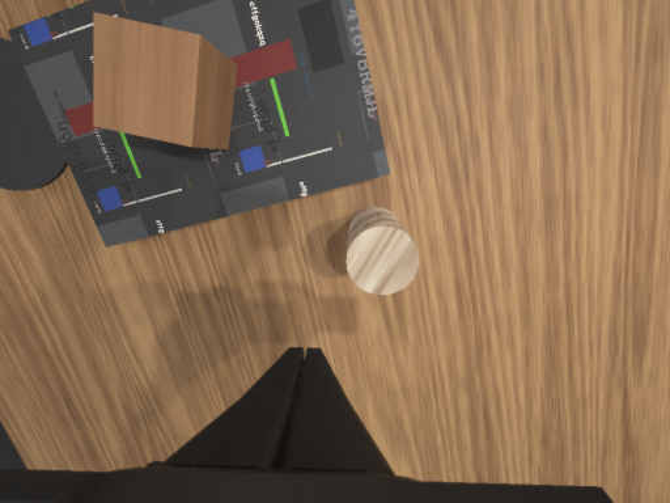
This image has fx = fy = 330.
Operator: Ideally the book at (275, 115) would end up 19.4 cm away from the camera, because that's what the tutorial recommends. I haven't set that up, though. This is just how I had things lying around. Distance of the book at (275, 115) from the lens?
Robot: The camera is 17.9 cm from the book at (275, 115).
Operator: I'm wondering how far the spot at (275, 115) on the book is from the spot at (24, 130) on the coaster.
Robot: I get 18.2 cm.
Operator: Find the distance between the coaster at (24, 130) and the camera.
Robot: Roughly 22 cm.
